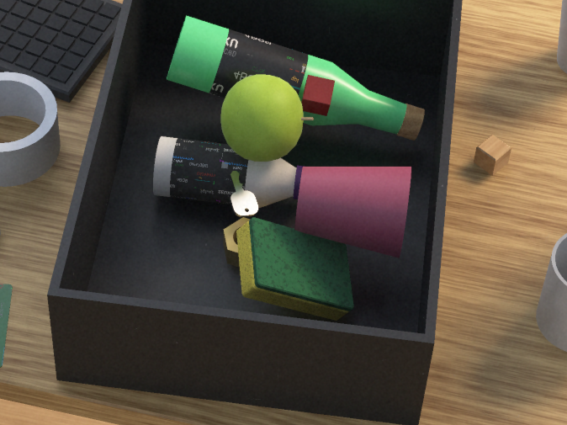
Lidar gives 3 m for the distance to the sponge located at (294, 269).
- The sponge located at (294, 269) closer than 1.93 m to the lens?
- No.
